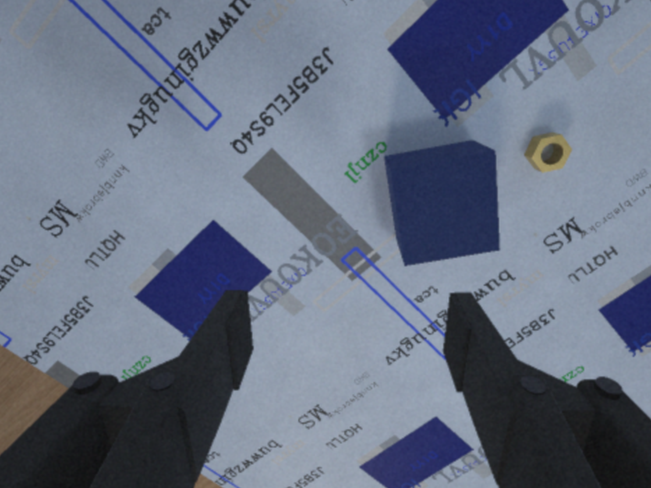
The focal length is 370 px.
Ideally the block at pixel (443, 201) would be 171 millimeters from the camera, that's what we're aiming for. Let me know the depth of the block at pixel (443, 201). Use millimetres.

182

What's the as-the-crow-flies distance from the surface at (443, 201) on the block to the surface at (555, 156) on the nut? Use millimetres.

77

